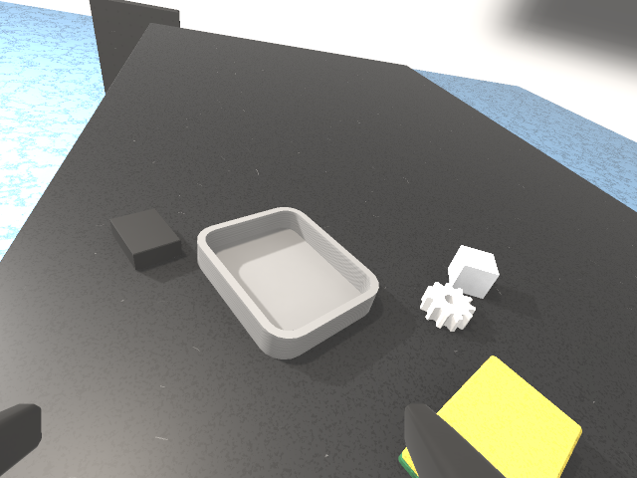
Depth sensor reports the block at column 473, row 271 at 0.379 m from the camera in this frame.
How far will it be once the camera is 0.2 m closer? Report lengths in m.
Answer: 0.179 m.
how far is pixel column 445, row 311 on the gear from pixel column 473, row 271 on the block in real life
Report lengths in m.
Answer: Approximately 0.067 m.
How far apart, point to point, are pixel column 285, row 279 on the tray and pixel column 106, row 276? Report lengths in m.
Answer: Approximately 0.164 m.
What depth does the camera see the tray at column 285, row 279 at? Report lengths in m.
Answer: Approximately 0.357 m.
